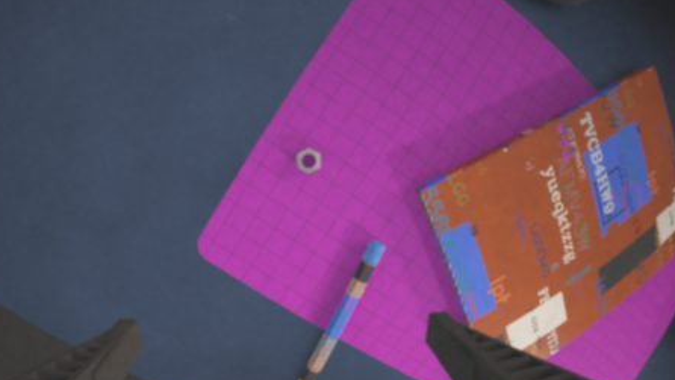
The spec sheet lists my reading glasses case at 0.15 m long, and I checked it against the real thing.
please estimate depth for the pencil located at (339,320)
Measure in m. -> 0.229
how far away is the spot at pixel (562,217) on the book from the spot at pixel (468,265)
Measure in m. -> 0.078
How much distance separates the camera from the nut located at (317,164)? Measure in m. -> 0.22
